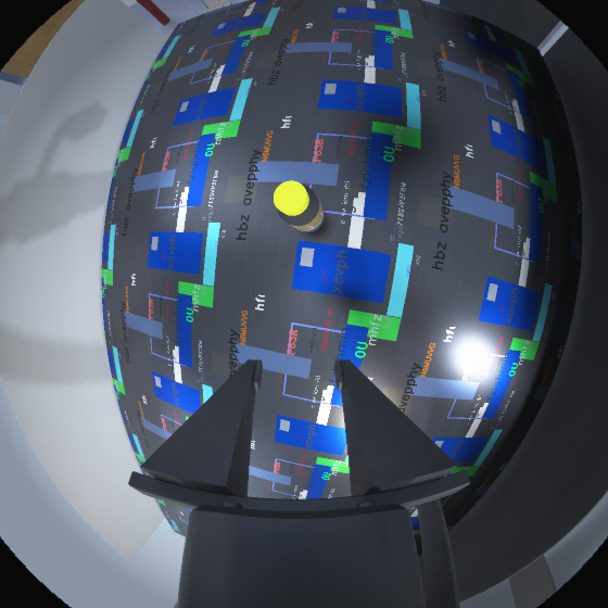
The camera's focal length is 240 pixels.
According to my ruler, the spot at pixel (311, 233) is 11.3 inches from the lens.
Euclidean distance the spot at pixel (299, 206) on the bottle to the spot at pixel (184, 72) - 17.9 inches
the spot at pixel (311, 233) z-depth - 11.3 inches
